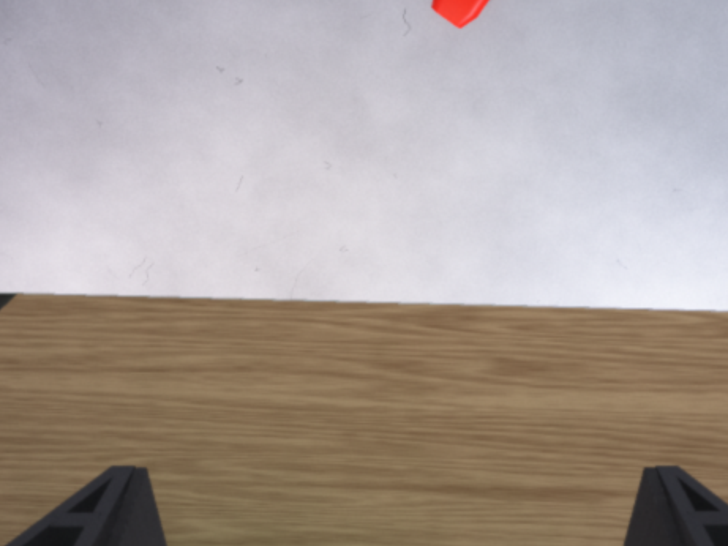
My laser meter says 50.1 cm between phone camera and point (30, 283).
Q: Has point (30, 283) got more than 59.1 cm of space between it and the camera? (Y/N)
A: N
